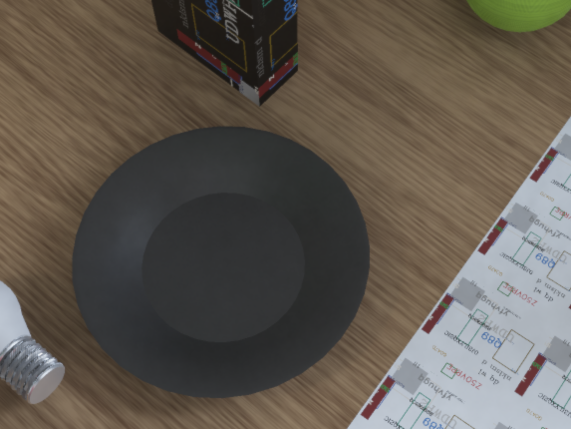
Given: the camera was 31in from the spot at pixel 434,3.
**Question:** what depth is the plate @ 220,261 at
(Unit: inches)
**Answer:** about 26.7in

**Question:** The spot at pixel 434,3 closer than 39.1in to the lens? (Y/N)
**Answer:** Y

